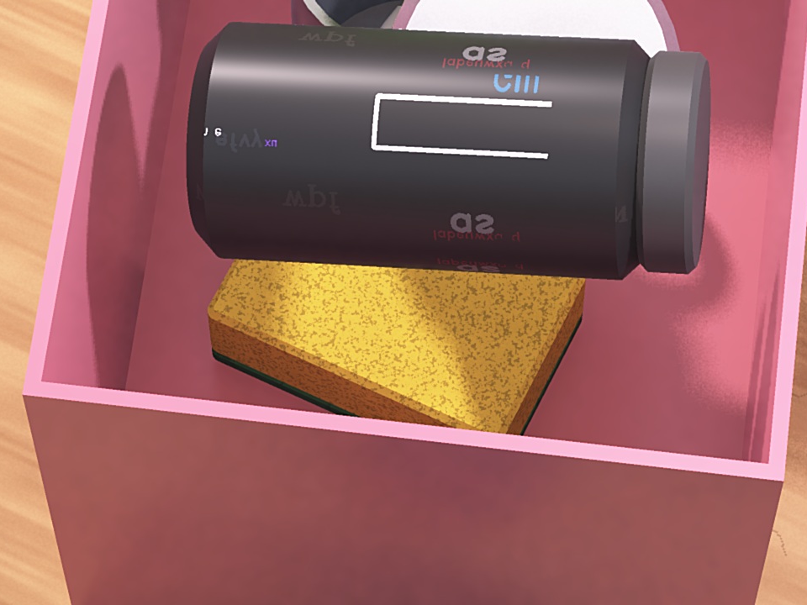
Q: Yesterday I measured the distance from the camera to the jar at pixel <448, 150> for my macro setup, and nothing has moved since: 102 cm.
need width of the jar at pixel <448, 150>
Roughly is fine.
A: 6 cm
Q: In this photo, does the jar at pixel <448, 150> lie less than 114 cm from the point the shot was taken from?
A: Yes.
